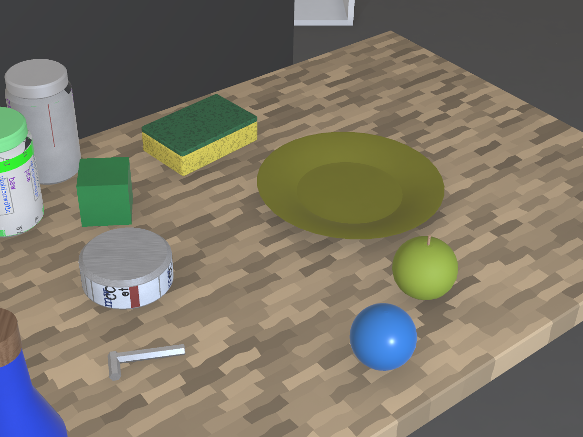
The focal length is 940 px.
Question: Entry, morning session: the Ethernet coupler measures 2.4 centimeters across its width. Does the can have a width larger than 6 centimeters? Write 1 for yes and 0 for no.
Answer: 1

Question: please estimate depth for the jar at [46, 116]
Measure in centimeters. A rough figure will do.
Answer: roughly 95 centimeters

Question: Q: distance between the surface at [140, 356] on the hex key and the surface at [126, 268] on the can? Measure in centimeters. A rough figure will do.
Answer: roughly 9 centimeters

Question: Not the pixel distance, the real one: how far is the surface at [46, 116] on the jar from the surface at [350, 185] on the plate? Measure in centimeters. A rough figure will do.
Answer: roughly 32 centimeters

